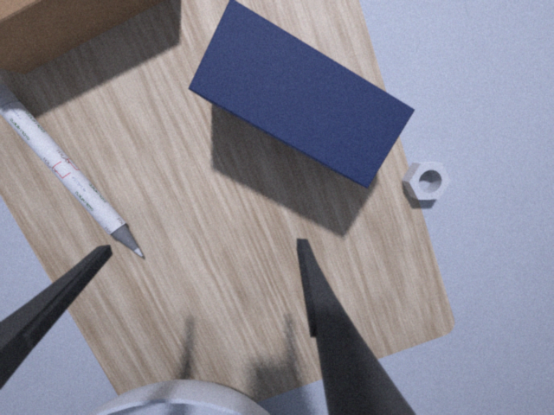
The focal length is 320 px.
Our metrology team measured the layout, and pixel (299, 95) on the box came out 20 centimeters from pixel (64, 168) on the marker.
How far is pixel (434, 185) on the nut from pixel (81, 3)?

Around 29.5 centimeters

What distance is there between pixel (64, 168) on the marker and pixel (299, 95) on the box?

20 centimeters

